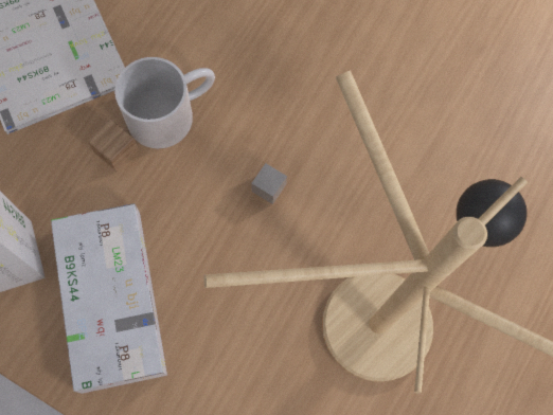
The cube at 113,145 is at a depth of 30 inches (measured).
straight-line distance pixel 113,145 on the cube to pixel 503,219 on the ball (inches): 16
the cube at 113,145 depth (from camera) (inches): 30
